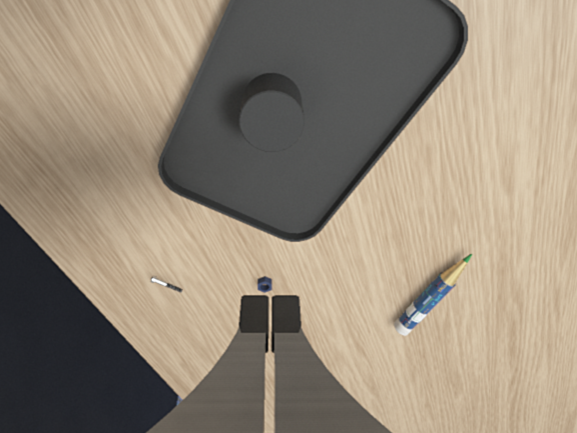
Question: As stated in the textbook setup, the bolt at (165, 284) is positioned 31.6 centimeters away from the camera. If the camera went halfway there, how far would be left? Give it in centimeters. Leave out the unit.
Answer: 15.8

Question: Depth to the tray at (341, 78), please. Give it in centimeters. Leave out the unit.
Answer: 22.3

